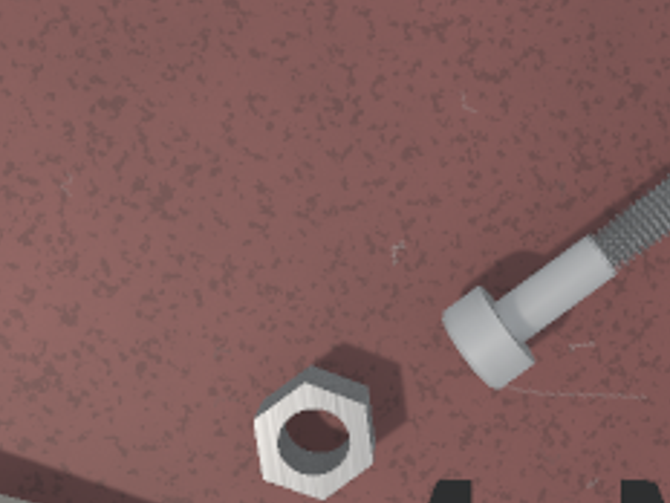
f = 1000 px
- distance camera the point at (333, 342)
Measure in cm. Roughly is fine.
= 25
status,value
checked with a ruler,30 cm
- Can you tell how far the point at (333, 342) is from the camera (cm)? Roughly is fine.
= 30
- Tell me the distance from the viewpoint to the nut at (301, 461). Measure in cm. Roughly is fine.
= 30
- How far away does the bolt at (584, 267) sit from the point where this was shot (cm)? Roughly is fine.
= 27
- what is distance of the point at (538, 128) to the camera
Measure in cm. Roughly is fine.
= 28
